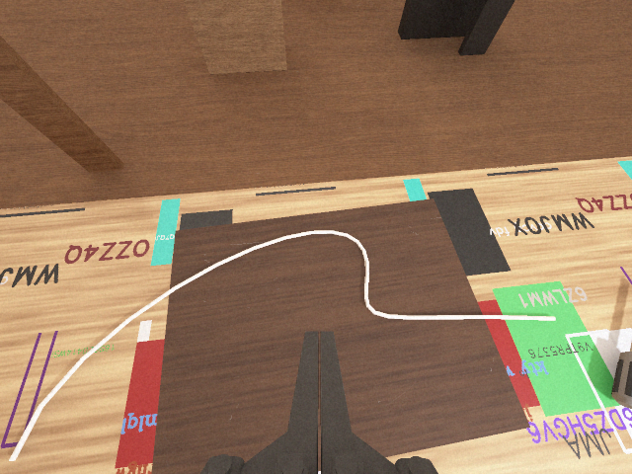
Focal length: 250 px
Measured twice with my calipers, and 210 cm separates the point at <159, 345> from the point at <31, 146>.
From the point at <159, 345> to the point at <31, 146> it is 210 cm.
